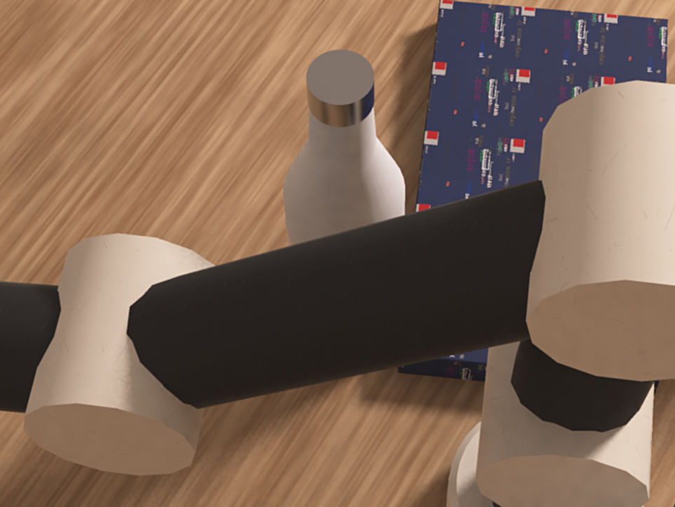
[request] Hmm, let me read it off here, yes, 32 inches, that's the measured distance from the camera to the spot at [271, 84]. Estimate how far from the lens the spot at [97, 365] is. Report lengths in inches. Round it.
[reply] Depth: 22 inches.
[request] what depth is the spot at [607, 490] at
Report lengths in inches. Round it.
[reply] The depth is 22 inches.
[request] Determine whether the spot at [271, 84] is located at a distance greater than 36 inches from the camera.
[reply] No.
